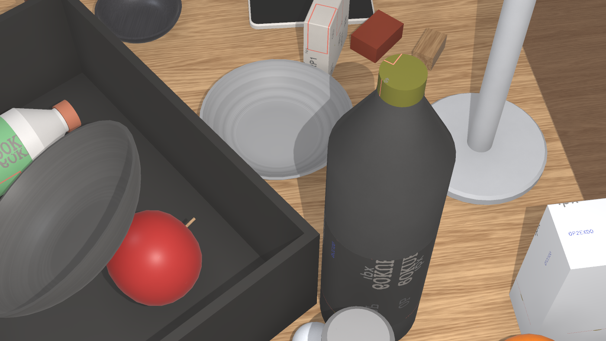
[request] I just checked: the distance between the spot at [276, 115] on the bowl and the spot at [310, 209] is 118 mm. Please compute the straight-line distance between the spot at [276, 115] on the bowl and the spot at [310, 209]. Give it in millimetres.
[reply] 118 mm
